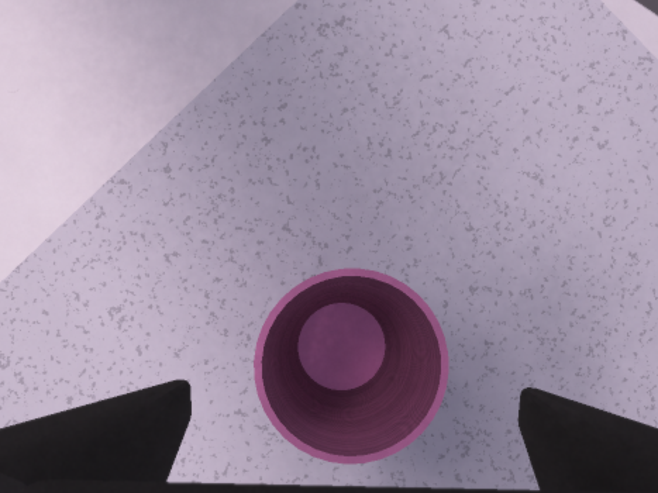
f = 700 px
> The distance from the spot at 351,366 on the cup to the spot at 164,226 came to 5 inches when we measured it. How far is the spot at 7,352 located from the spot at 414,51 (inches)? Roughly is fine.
About 11 inches
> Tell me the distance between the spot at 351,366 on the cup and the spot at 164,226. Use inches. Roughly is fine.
5 inches
